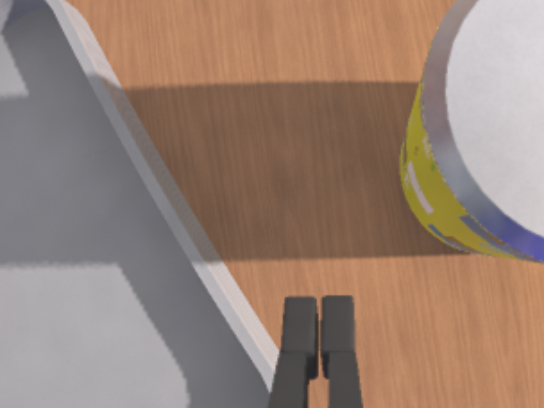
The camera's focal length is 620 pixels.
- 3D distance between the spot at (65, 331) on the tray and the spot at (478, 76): 0.201 meters
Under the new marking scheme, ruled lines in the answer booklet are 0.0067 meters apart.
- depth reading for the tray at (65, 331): 0.247 meters
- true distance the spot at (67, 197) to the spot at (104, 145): 0.027 meters
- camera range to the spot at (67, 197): 0.25 meters
